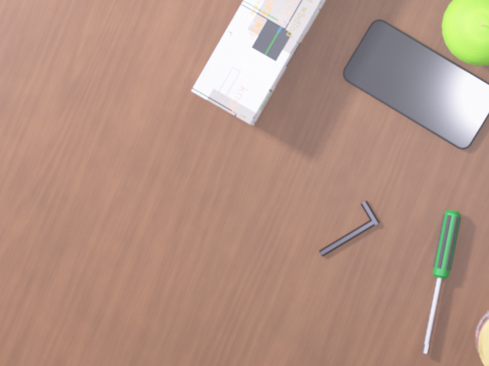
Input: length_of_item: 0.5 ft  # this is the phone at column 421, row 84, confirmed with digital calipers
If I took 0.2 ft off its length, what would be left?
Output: 0.3 ft
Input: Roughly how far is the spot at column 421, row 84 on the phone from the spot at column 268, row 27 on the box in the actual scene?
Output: 0.6 ft
